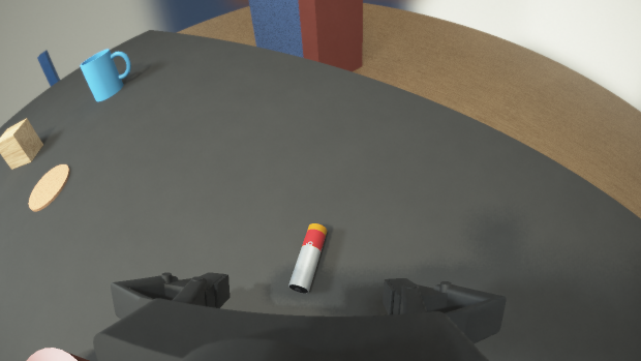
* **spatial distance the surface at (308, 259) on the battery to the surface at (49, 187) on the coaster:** 39.2 cm.
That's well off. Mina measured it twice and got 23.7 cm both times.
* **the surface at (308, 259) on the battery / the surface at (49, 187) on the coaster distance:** 23.7 cm.
